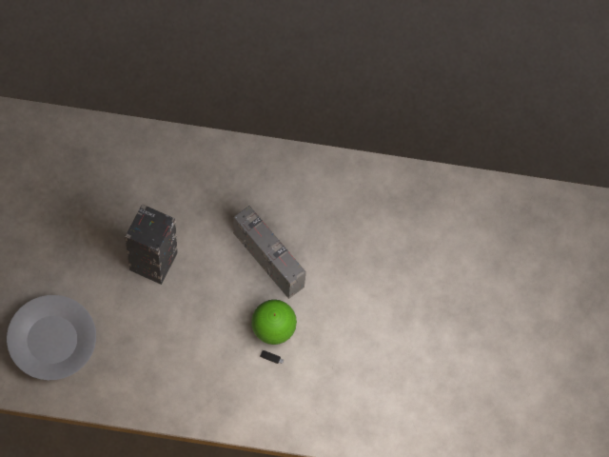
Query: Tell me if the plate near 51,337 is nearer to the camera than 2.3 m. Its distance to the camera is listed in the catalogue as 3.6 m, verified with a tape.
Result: No.
